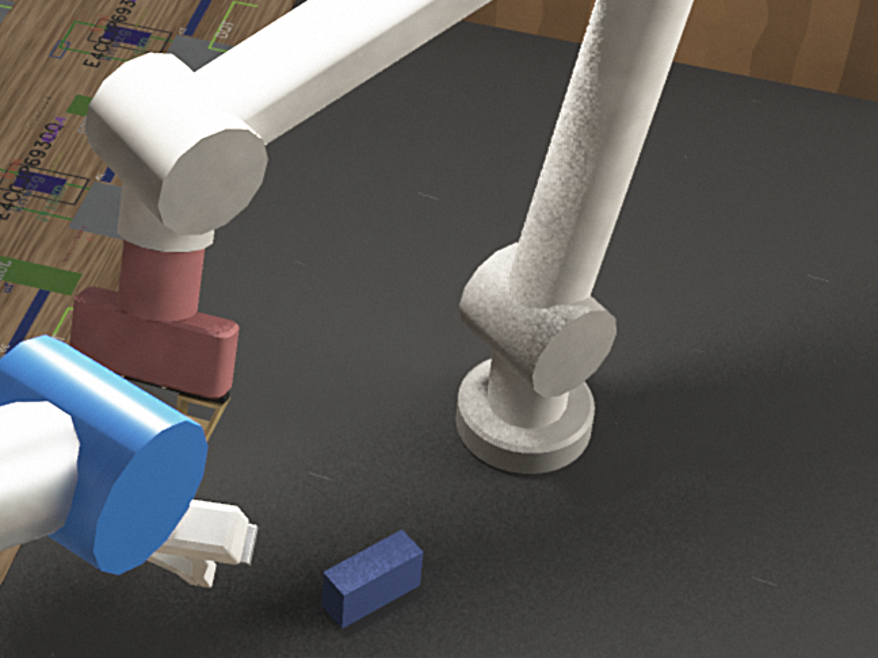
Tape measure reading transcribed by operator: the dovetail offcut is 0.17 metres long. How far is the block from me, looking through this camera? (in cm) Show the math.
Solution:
Real size ≈ 9.3 cm
Edge pixels: (323, 605), (421, 551)
Apparent size = √((421 - 323)² + (605 - 551)²) = 112 px
Focal length ≈ 2200 px
Depth = focal length × real size / apparent size = 2200 × 9.3 / 112 = 182.7 cm
